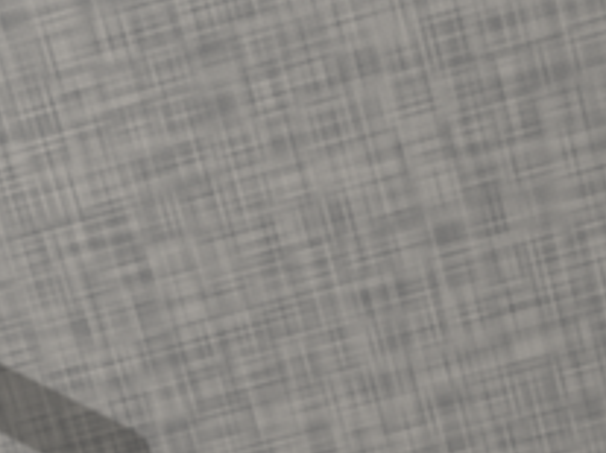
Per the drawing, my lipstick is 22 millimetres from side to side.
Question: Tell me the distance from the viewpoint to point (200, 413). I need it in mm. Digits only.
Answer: 440

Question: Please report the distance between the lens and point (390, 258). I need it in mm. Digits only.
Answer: 434

